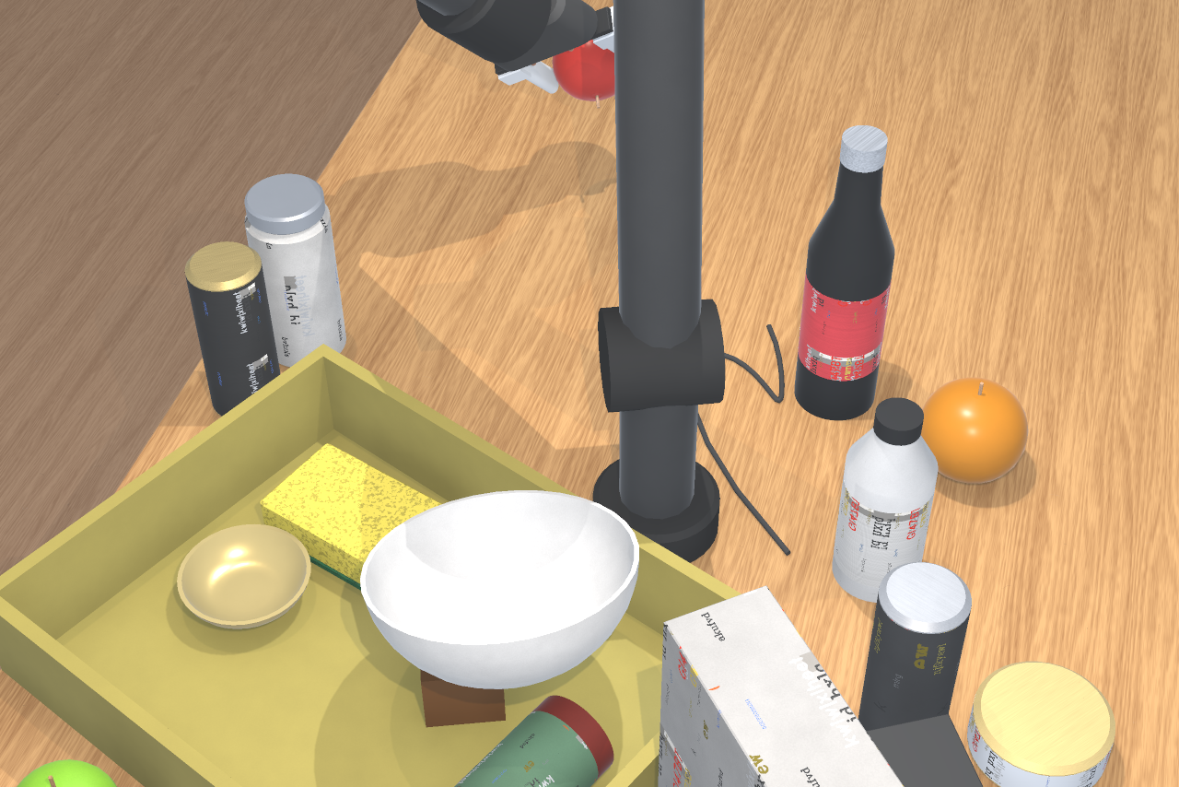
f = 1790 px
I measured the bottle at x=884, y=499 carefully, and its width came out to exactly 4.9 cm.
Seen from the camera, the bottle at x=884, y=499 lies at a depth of 96.1 cm.
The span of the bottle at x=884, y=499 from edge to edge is 4.9 cm.
